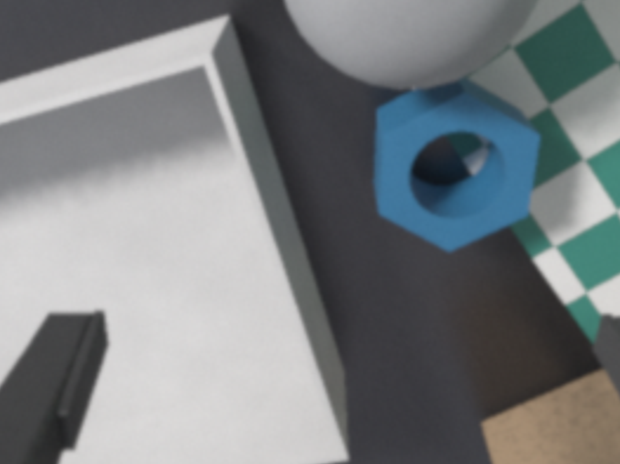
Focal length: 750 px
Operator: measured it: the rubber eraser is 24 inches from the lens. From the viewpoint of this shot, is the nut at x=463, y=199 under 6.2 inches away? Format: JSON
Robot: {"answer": false}
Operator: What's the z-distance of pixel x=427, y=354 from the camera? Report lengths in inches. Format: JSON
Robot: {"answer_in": 9.7}
